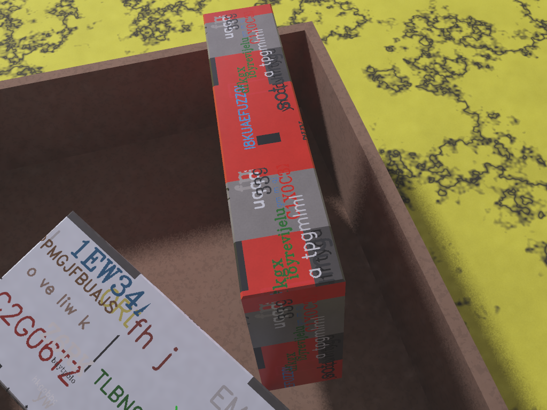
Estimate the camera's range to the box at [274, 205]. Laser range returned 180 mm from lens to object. 180 mm
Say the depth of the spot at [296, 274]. 164 mm
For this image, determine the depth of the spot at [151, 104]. 315 mm
